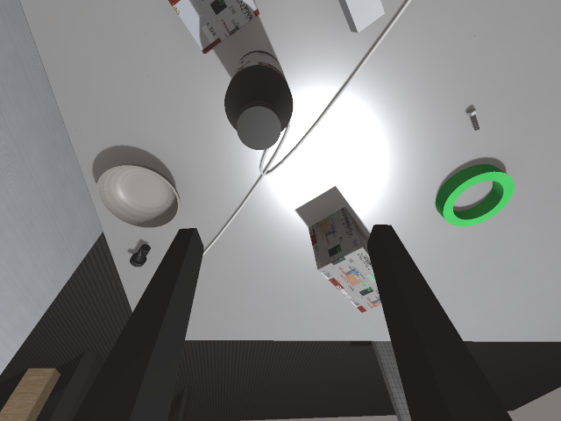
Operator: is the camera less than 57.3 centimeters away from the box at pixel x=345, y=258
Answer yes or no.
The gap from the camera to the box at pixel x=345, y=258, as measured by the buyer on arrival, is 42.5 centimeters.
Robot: yes
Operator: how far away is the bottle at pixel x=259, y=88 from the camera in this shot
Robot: It's 21.5 centimeters away.
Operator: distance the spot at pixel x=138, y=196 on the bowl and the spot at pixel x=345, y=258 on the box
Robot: I get 36.8 centimeters.
